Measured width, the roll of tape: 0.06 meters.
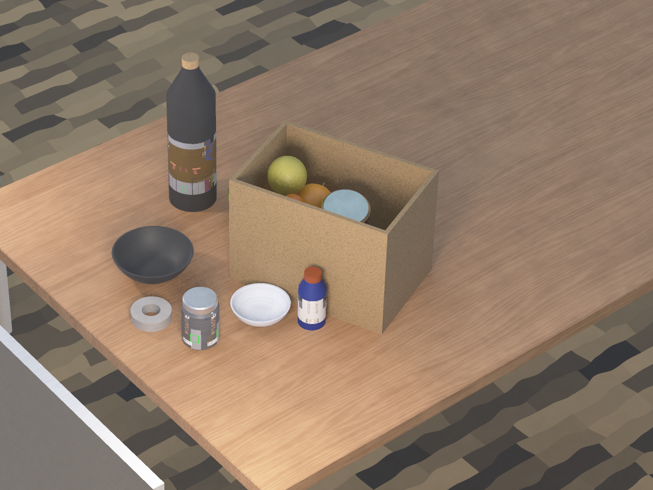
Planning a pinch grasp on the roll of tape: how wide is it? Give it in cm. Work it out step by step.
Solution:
Real span: about 6.0 cm (from the question)
So the width is 6.0 cm.
